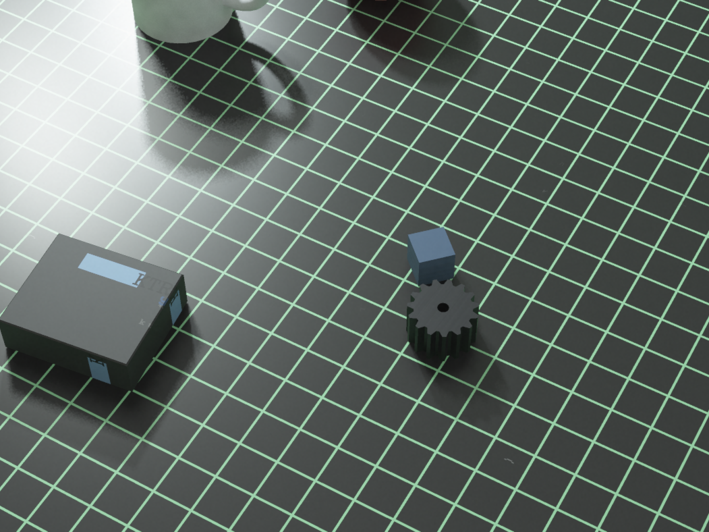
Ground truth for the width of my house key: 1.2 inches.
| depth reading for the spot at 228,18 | 42 inches. |
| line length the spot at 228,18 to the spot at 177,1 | 2 inches. |
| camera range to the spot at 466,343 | 34 inches. |
